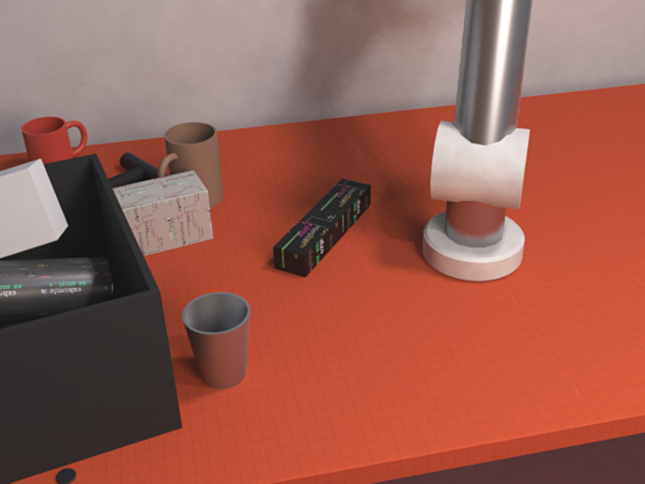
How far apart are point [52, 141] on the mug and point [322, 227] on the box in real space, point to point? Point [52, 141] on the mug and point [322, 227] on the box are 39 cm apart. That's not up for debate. 39 cm.
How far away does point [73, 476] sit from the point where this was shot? 67 cm.
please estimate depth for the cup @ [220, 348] 72 cm.
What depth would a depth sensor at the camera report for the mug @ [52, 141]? 106 cm.
